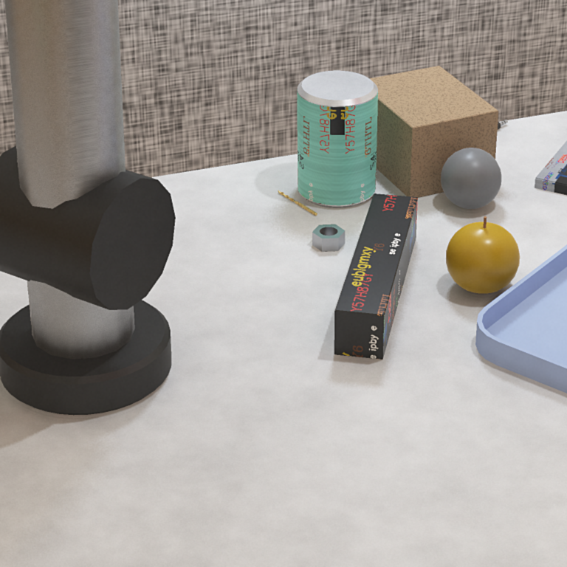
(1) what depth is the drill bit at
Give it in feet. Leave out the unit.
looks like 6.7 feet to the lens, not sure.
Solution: 5.1
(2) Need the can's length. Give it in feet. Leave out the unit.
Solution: 0.4
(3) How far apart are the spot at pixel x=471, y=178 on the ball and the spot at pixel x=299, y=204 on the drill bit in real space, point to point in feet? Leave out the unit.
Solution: 0.5
